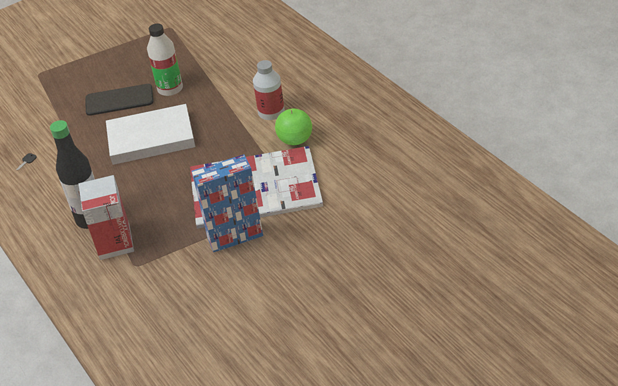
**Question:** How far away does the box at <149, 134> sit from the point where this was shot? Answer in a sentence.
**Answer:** The depth of the box at <149, 134> is 6.5 feet.

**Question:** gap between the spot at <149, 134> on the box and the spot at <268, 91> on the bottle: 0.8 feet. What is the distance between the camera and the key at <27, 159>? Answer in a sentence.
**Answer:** Along the camera's viewing axis, the key at <27, 159> is 6.2 feet out.

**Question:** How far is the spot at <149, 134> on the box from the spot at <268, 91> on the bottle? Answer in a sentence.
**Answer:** A string stretched from the spot at <149, 134> on the box to the spot at <268, 91> on the bottle would measure 0.8 feet.

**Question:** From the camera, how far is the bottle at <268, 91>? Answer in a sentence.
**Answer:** In camera coordinates, the bottle at <268, 91> has a depth of 6.1 feet.

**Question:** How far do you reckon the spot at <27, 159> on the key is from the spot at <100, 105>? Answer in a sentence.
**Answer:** From the spot at <27, 159> on the key to the spot at <100, 105> it is 0.6 feet.

